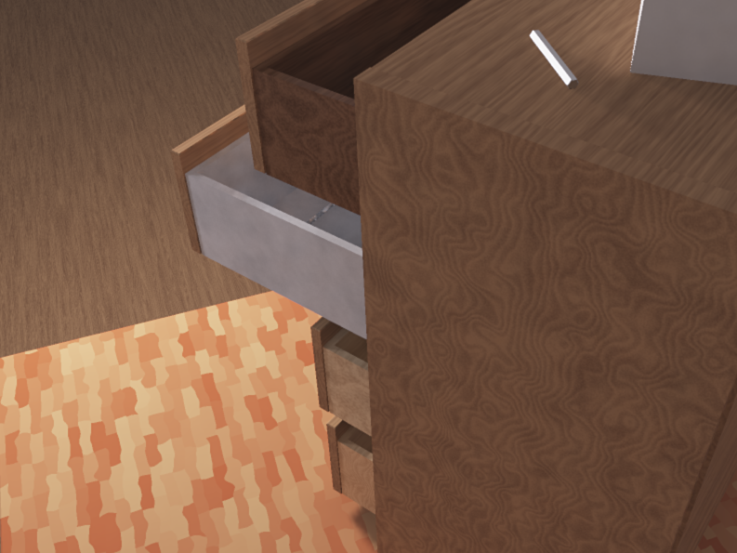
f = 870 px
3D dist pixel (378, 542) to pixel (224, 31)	322.3 cm
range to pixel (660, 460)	59.7 cm
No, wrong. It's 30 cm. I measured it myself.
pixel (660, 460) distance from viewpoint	30 cm
